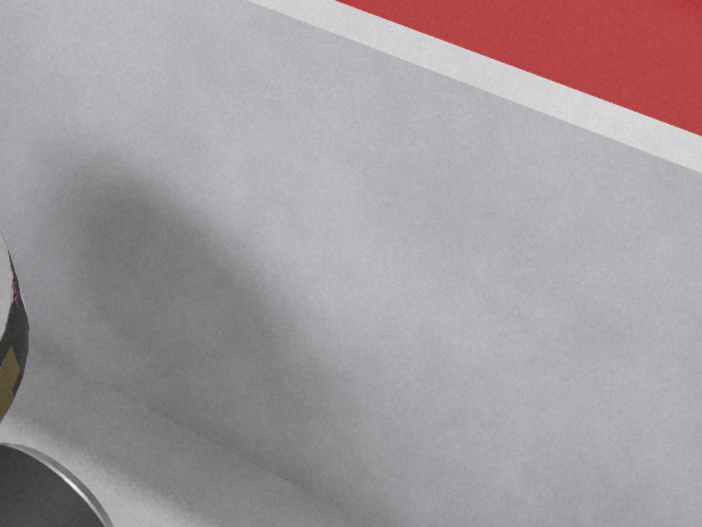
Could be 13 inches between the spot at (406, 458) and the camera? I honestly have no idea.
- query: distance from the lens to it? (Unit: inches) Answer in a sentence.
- The z-distance from the camera to the spot at (406, 458) is 16.8 inches.
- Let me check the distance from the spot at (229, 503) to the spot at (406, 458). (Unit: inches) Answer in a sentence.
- Between the spot at (229, 503) and the spot at (406, 458), the distance is 2.5 inches.
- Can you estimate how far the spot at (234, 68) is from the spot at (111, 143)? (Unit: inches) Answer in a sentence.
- The segment joining the spot at (111, 143) and the spot at (234, 68) has a length of 2.3 inches.
